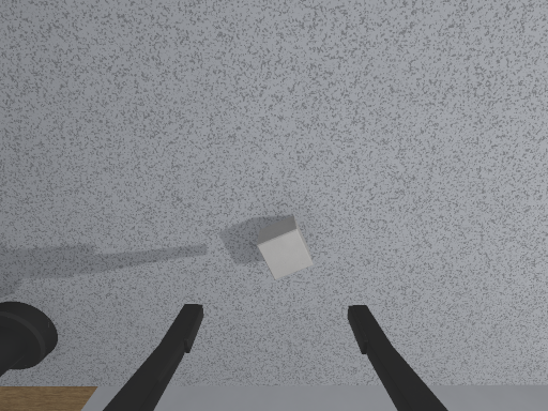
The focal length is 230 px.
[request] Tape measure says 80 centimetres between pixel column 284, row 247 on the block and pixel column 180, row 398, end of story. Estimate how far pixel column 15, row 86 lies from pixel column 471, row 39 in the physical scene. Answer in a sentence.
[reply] Measured point to point, pixel column 471, row 39 and pixel column 15, row 86 are 55 centimetres apart.
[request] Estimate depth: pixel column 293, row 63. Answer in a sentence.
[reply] Measured from the camera, pixel column 293, row 63 is 27.5 centimetres away.
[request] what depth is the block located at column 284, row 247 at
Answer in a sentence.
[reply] The camera is separated from the block located at column 284, row 247 by 28.3 centimetres.
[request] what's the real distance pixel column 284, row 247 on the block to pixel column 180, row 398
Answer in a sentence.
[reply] The direct distance between pixel column 284, row 247 on the block and pixel column 180, row 398 works out to 80 centimetres.
